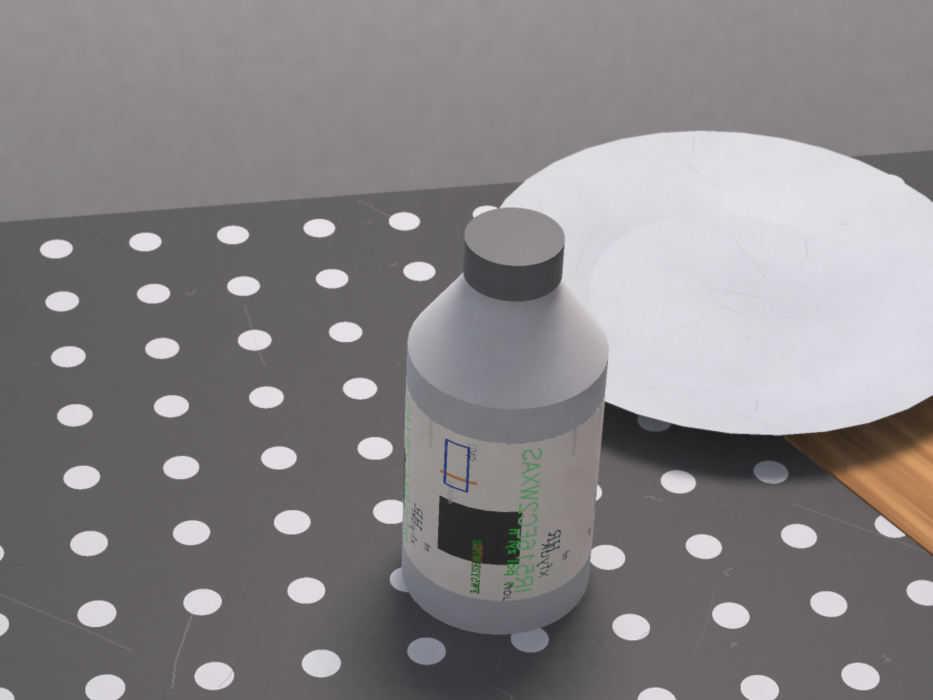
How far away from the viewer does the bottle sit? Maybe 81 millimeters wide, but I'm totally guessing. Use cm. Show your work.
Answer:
Physical size ≈ 6.1 cm
Endpoints: (405, 413), (601, 428)
Apparent size = √((601 − 405)² + (428 − 413)²) = 197 px
Focal length ≈ 2480 px
Depth = focal length × physical size / apparent size = 2480 × 6.1 / 197 = 76.8 cm
